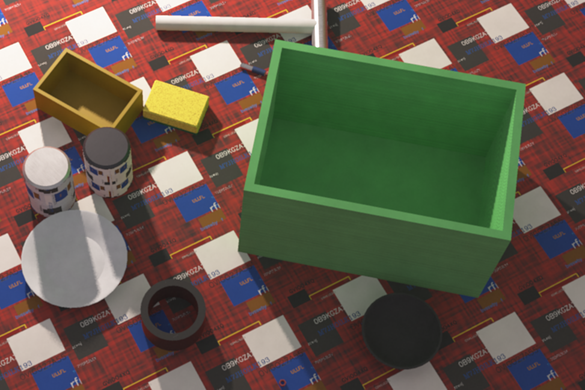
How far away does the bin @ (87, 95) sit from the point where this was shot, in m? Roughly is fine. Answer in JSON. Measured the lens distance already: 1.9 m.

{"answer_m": 1.9}

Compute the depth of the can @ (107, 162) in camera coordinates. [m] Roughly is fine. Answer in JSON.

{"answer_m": 1.7}

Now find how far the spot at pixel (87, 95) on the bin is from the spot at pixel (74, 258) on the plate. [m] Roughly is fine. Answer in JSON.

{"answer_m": 0.3}

